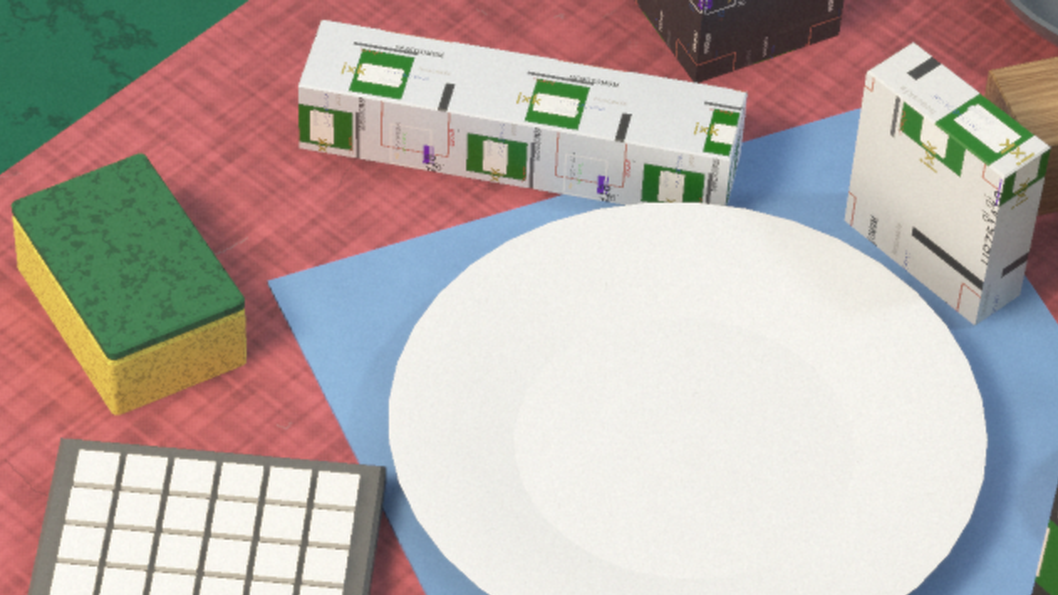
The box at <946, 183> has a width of 0.09 meters.
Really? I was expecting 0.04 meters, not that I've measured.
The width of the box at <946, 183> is 0.09 meters.
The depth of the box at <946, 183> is 1.5 meters.
